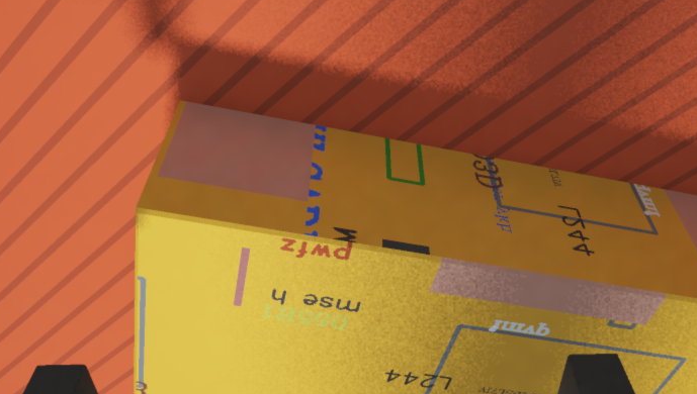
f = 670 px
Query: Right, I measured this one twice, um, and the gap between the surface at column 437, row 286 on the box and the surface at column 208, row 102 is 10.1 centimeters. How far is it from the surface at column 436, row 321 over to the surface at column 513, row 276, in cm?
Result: 3 centimeters
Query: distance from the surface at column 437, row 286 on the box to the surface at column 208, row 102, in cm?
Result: 10.1 centimeters
